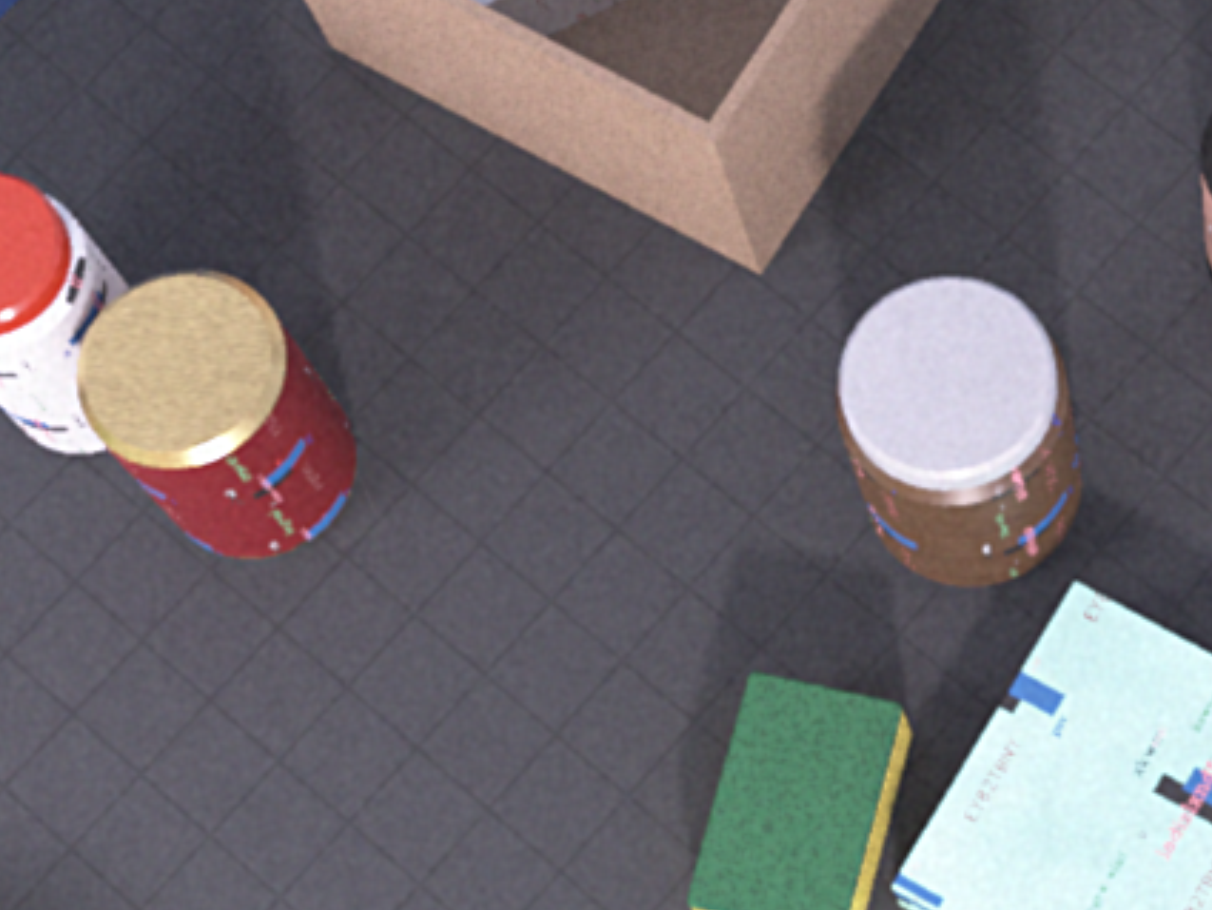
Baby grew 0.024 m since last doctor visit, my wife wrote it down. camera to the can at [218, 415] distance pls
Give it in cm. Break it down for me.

Actual span ≈ 7.1 cm
Edge pixels: (135, 477), (301, 352)
Span in pixels = sqrt((301 - 135)^2 + (477 - 352)^2) = 208 px
Focal length ≈ 3550 px
Distance from the camera = focal length * actual span / span in pixels = 3550 * 7.1 / 208 = 121.2 cm
